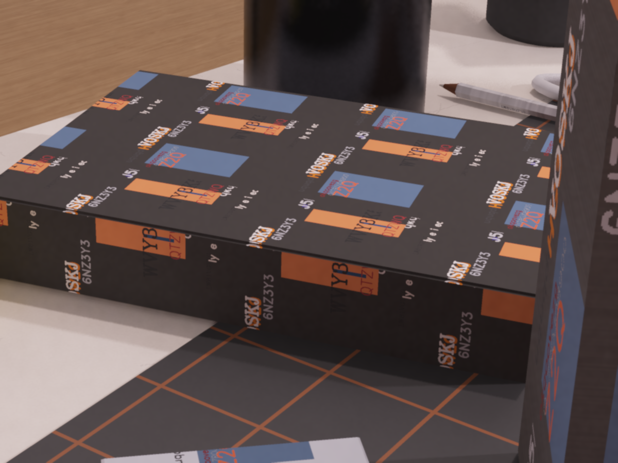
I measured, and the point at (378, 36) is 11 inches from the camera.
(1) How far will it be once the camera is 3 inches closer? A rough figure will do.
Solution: 8 inches
